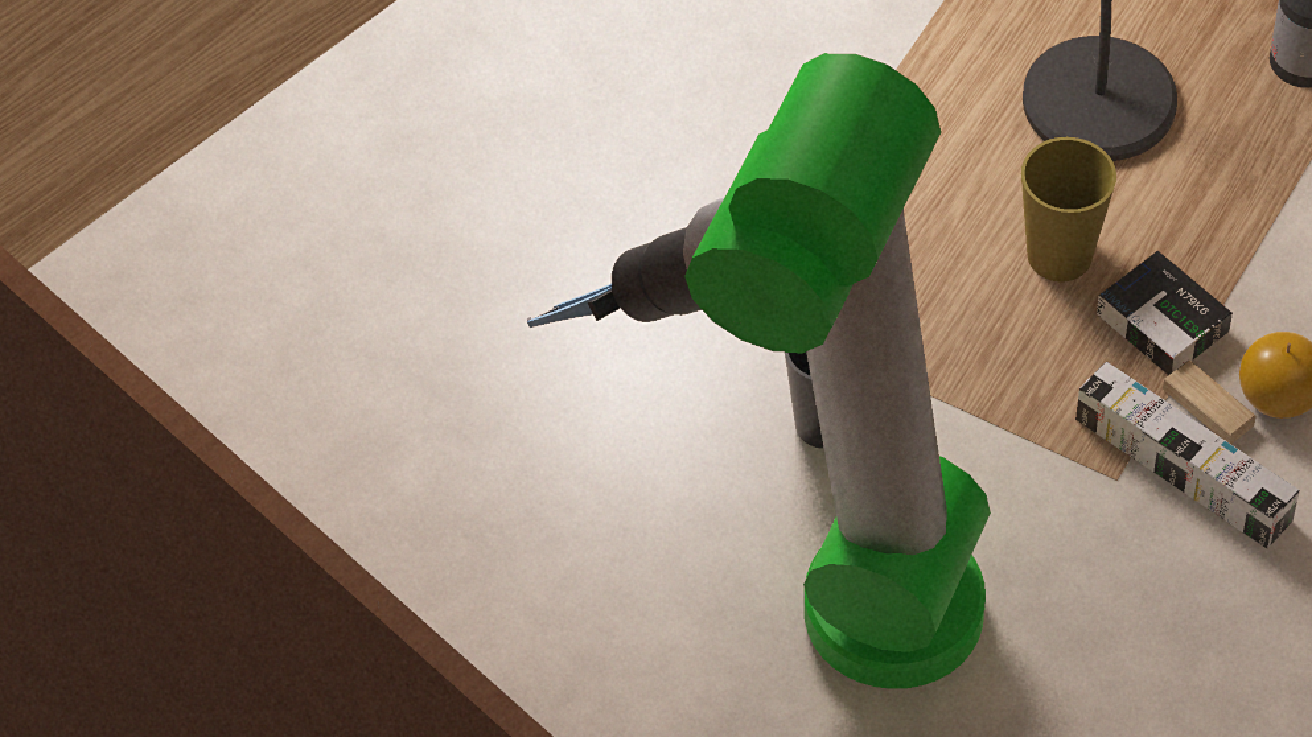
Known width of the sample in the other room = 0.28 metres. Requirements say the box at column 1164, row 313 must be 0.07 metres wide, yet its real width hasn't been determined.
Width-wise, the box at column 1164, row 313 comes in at 0.09 metres.
